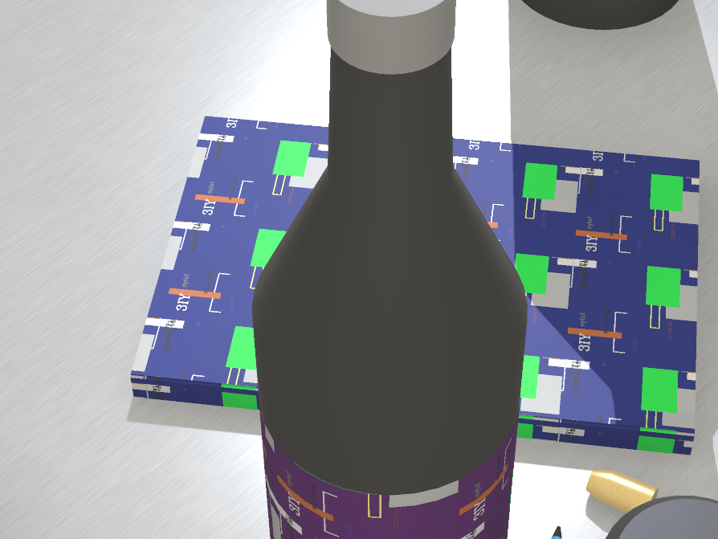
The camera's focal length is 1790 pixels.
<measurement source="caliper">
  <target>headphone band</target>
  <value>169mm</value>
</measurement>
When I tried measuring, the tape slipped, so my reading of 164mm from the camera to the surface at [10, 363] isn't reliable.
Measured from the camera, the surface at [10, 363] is 721mm away.
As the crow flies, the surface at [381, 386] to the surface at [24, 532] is 249mm.
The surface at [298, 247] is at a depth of 466mm.
